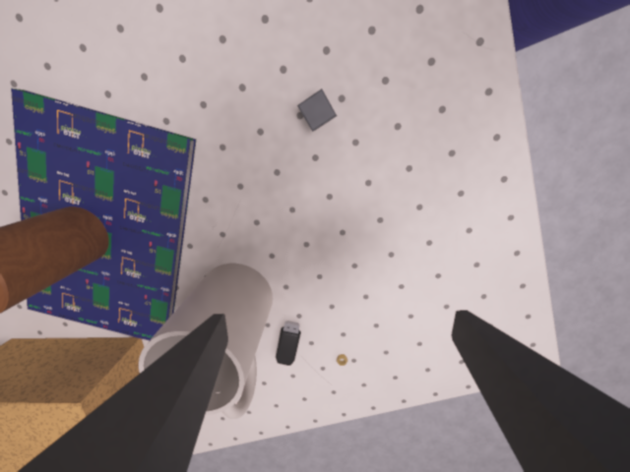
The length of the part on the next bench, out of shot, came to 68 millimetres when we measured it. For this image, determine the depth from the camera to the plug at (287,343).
~282 millimetres.

